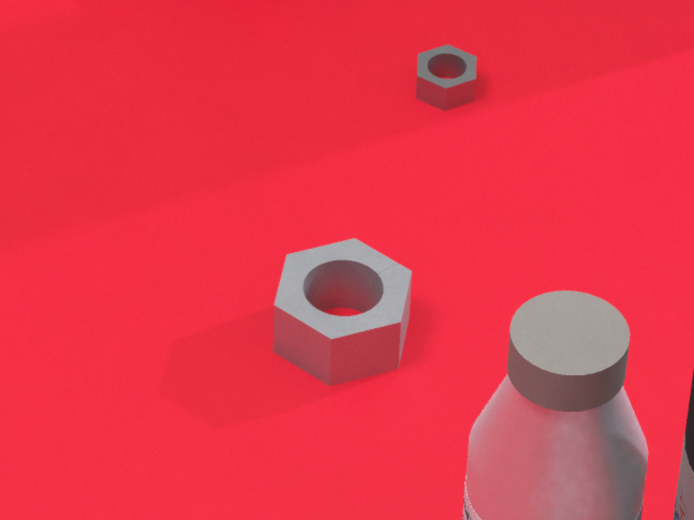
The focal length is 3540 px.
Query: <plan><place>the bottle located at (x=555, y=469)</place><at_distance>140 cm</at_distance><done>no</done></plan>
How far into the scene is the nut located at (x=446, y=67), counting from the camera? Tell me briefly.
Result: Looks like 116.4 cm.
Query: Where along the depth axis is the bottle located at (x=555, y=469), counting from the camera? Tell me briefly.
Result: The bottle located at (x=555, y=469) sits about 89.2 cm away.
